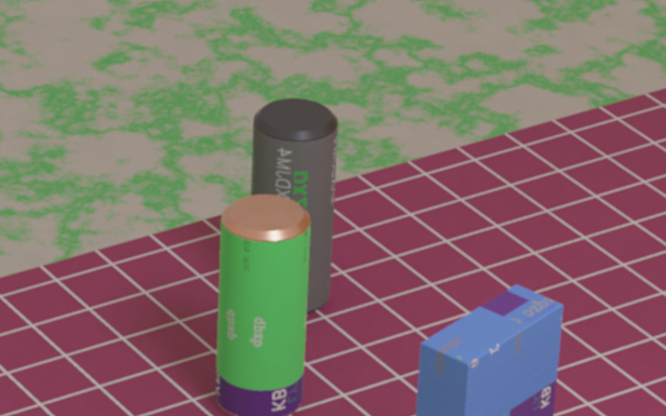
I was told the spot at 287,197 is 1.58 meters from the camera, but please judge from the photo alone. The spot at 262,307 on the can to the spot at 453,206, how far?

A straight line from the spot at 262,307 on the can to the spot at 453,206 would be 0.32 meters long.

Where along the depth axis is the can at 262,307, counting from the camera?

The distance between the lens and the can at 262,307 is 2.05 meters.

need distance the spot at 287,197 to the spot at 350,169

The Euclidean distance from the spot at 287,197 to the spot at 350,169 measures 1.56 meters.

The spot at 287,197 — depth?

In camera coordinates, the spot at 287,197 has a depth of 2.16 meters.

